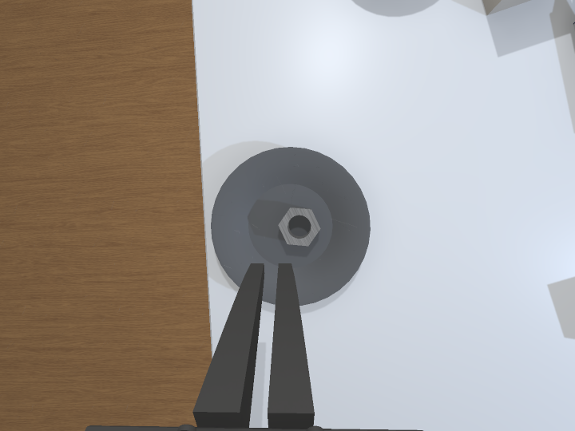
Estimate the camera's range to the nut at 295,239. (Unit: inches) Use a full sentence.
The range from the camera to the nut at 295,239 is 9.7 inches.
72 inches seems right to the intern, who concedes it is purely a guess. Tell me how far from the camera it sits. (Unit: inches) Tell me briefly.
The nut at 295,239 sits 9.7 inches from the camera.
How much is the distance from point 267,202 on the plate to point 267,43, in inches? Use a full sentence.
The 3D distance between point 267,202 on the plate and point 267,43 comes to 5.8 inches.
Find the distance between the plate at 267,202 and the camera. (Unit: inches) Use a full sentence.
The camera sees the plate at 267,202 at a depth of 10.4 inches.
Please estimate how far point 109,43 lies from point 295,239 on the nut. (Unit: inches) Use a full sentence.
As the crow flies, point 295,239 on the nut to point 109,43 is 46.3 inches.
